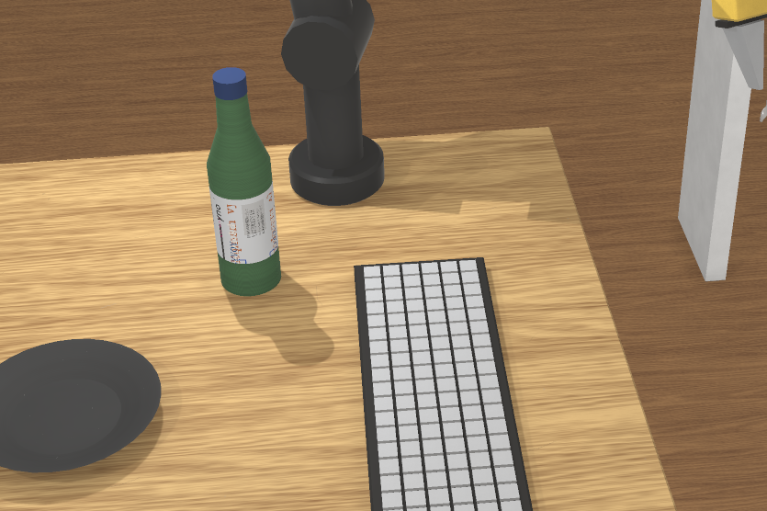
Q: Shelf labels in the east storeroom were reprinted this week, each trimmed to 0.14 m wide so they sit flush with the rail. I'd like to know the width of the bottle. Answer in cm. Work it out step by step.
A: Distance from the camera ≈ 133.5 cm
Edges: (209, 184), (272, 178)
Size in the image = √((272 − 209)² + (184 − 178)²) = 63 px
Focal length ≈ 1420 px
Actual size = distance from the camera × size in the image / focal length = 133.5 × 63 / 1420 = 5.9 cm
